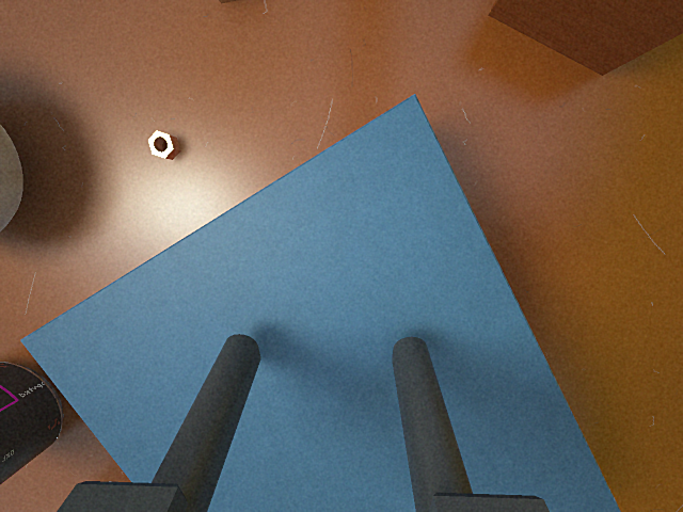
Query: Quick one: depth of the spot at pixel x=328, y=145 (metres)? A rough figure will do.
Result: 0.15 m
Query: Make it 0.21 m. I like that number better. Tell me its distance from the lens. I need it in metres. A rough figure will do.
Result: 0.15 m
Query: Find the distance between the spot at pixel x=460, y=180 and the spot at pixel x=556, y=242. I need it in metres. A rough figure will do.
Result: 0.06 m
